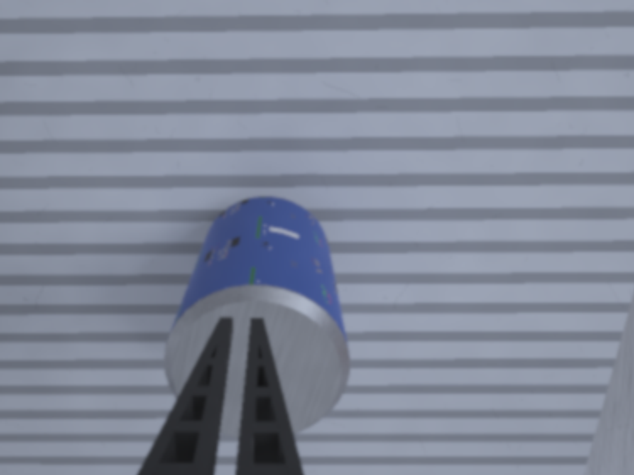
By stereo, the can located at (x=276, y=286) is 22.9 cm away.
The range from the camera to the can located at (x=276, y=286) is 22.9 cm.
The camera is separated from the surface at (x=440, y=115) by 33.2 cm.
